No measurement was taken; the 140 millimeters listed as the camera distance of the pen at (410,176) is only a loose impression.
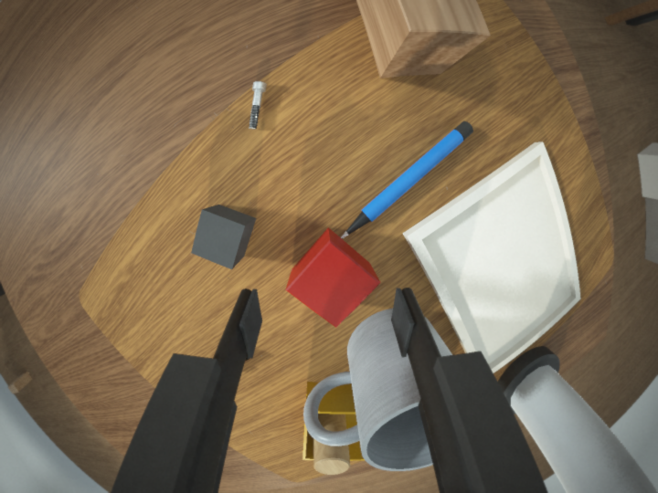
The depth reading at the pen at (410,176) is 171 millimeters.
